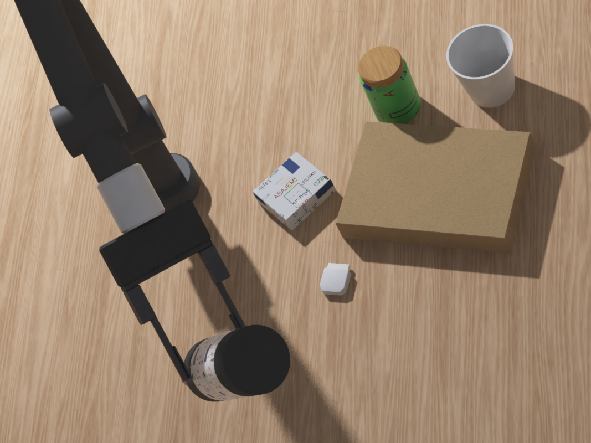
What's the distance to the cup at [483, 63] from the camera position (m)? Roughly 2.42 metres
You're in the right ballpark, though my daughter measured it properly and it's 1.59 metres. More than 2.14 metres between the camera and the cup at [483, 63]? Nope
